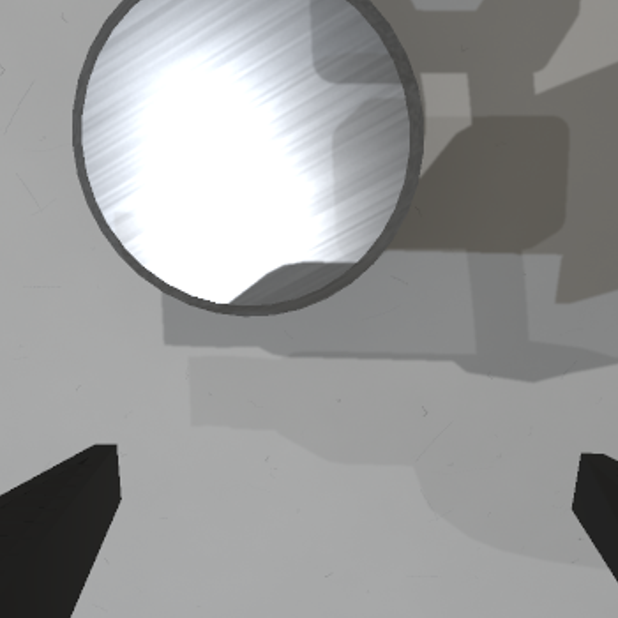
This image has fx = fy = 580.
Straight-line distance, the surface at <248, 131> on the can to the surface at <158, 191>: 2.6 cm.
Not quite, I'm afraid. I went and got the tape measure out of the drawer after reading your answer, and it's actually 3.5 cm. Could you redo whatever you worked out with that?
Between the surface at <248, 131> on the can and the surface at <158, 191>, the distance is 3.5 cm.
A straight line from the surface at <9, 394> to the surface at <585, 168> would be 26.2 cm long.
